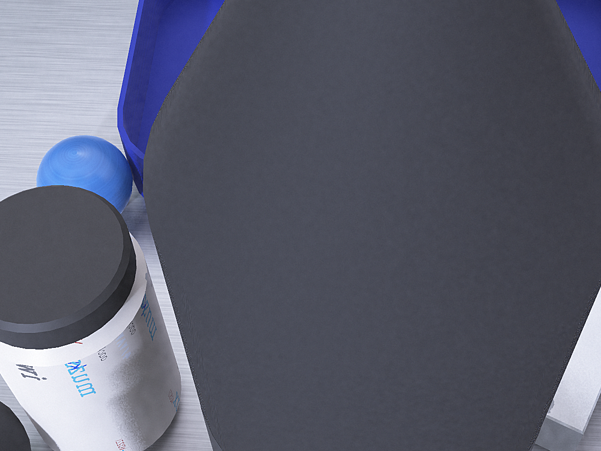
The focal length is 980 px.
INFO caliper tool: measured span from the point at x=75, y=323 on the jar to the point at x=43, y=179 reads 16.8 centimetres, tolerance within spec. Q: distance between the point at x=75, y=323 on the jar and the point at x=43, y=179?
16.8 centimetres
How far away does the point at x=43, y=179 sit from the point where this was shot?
50.4 centimetres
